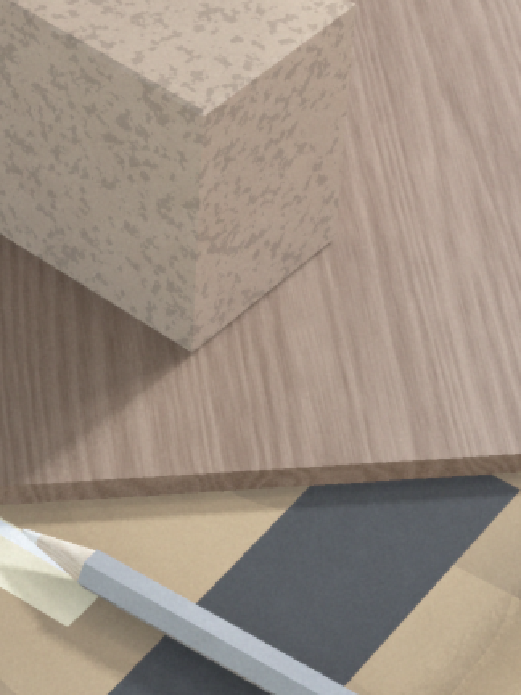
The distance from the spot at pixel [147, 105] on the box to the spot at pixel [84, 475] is 2.8 inches.
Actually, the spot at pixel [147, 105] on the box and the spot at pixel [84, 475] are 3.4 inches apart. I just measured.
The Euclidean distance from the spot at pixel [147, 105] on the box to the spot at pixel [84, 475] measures 3.4 inches.
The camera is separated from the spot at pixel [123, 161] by 27.9 inches.
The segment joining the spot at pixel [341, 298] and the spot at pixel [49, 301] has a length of 2.8 inches.
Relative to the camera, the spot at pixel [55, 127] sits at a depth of 28.3 inches.
